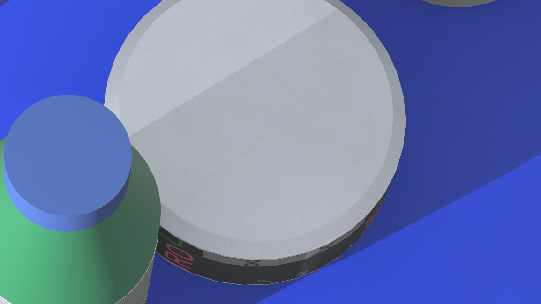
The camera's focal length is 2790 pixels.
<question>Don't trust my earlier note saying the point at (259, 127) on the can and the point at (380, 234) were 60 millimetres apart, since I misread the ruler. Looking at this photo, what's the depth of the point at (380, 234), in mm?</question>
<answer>806 millimetres</answer>
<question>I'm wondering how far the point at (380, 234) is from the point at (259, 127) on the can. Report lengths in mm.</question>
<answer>55 millimetres</answer>
